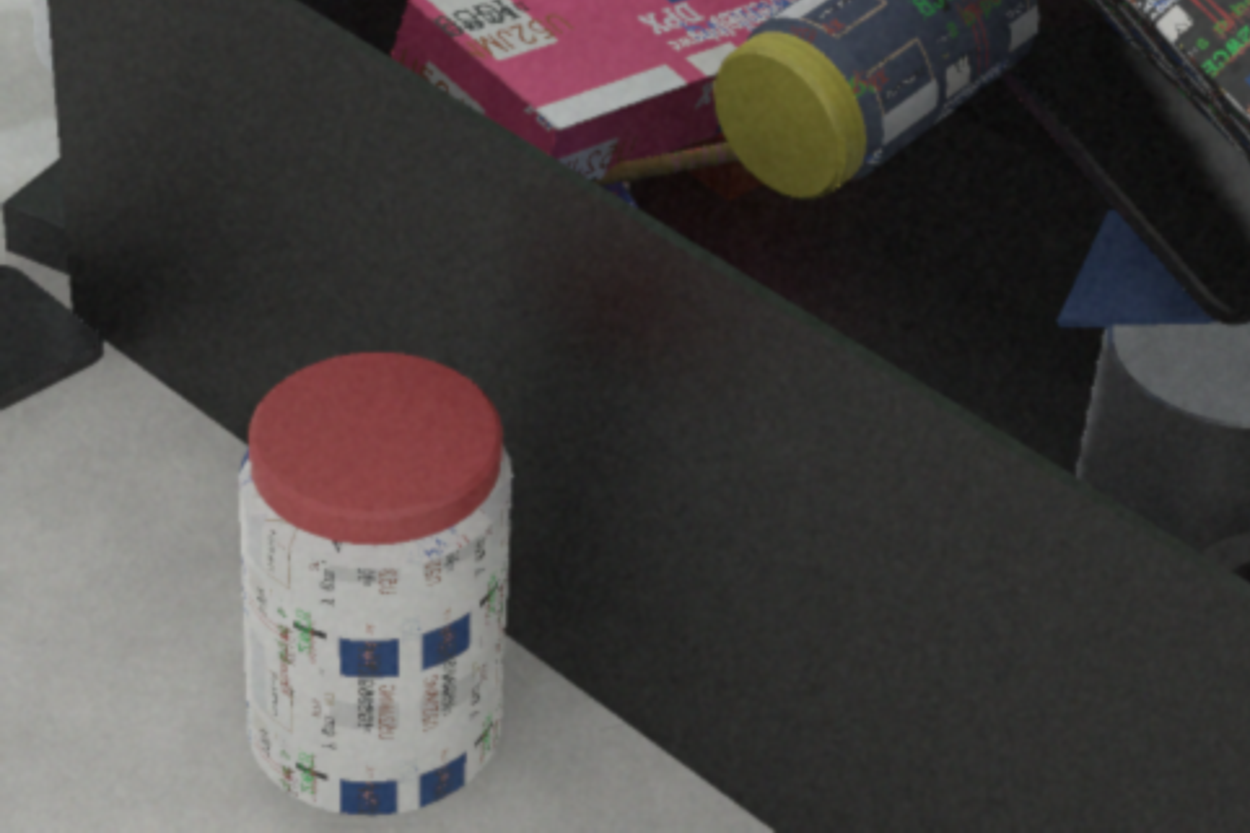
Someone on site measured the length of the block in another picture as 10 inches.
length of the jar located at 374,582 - 6 inches
